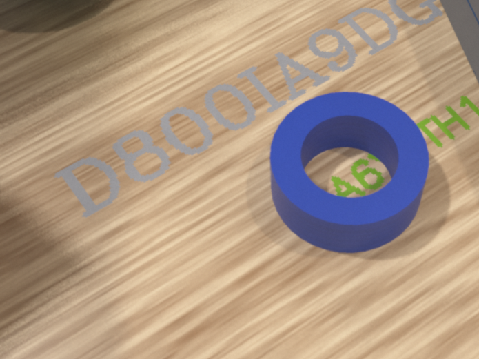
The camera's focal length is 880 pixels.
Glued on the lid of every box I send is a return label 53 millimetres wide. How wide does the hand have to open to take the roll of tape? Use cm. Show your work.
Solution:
Distance from the camera ≈ 28.2 cm
Edges: (270, 172), (427, 172)
Apparent span = 427 − 270 = 157 px
Physical span = distance from the camera × apparent span / focal length = 28.2 × 157 / 880 = 5.0 cm
